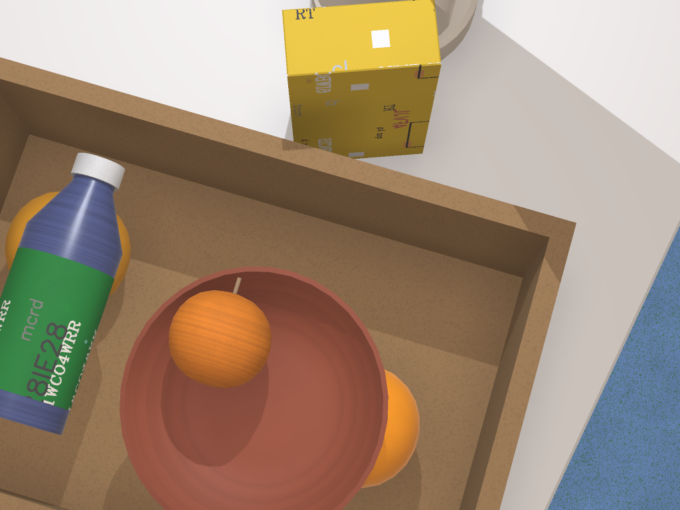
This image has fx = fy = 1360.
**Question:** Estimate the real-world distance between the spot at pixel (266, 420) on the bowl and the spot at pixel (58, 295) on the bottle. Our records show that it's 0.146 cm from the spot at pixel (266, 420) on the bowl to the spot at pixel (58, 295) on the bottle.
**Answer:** 0.146 cm can't be right. It looks like about 0.146 m.

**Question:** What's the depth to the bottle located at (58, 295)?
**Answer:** 0.778 m.

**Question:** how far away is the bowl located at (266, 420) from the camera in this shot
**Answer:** 0.818 m.

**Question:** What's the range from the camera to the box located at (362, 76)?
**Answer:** 0.78 m.

